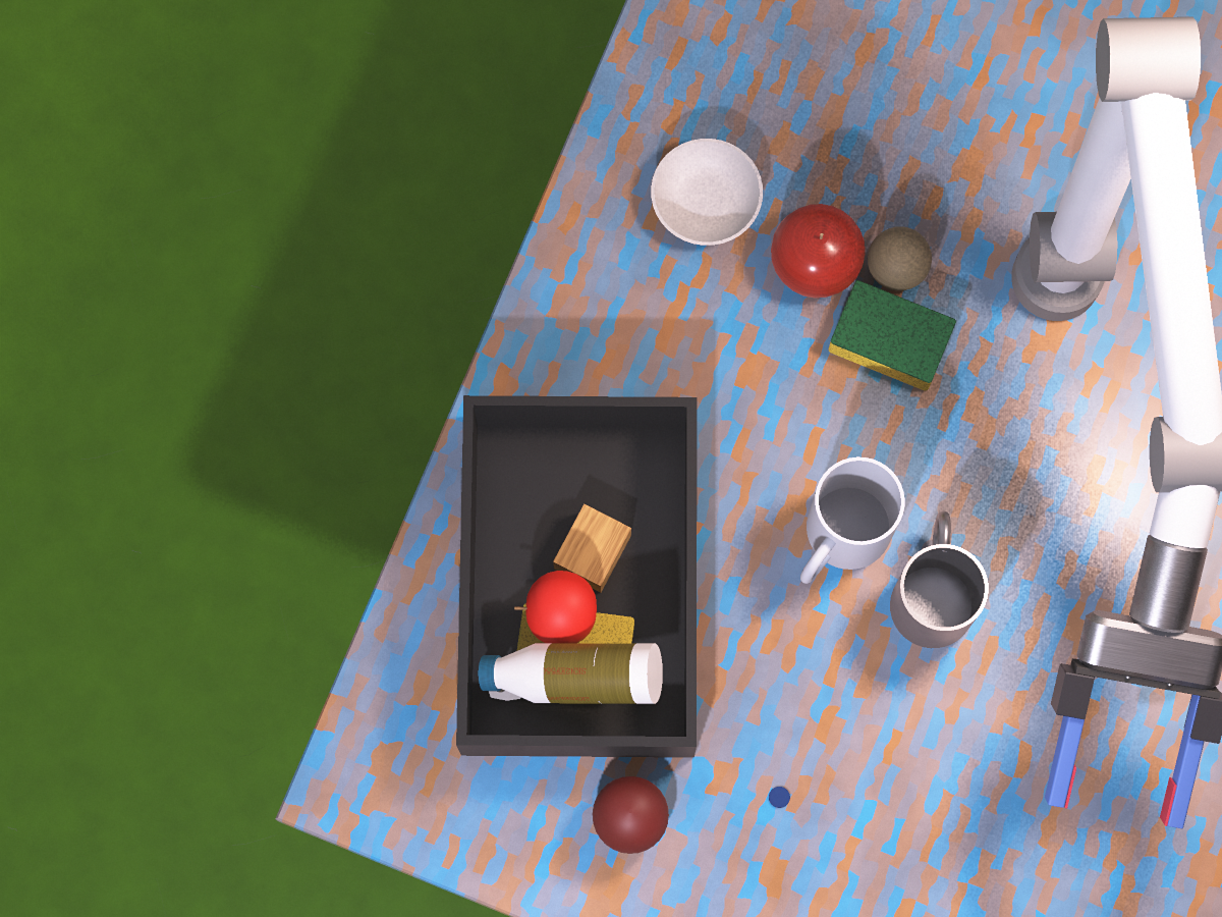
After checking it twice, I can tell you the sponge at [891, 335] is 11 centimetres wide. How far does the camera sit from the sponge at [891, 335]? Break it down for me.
Physical size = 11.0 cm, as given
Edges: (842, 315), (941, 355)
Size in pixels = √((941 - 842)² + (355 - 315)²) = 107 px
Focal length ≈ 2770 px
Depth = focal length × physical size / size in pixels = 2770 × 11.0 / 107 = 284.8 cm
